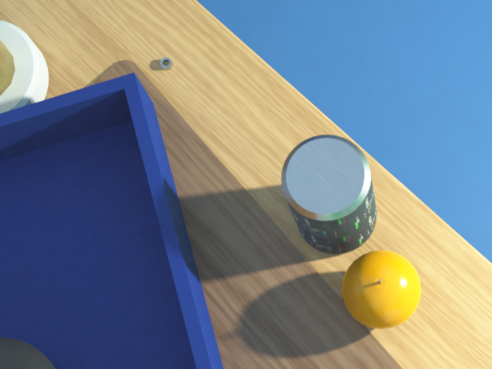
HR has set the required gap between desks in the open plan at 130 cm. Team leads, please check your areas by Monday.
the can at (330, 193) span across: 6 cm
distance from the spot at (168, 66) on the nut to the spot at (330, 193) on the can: 24 cm
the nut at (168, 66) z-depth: 110 cm
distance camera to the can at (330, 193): 93 cm
